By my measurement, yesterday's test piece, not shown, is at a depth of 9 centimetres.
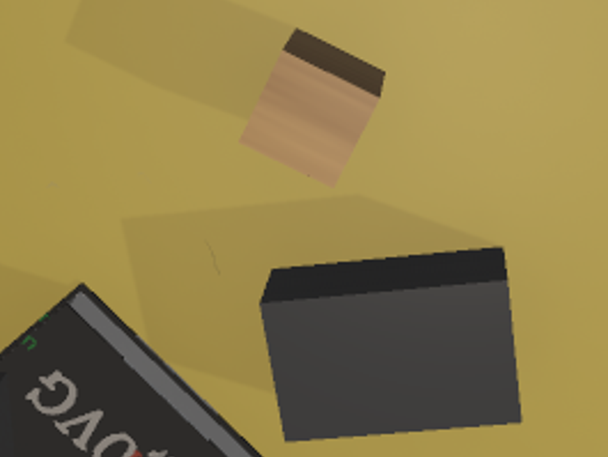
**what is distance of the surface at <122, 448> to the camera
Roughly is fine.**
approximately 32 centimetres

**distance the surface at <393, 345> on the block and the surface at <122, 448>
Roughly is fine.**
approximately 9 centimetres

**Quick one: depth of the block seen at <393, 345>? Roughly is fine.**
approximately 29 centimetres

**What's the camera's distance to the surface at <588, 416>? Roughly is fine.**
approximately 31 centimetres

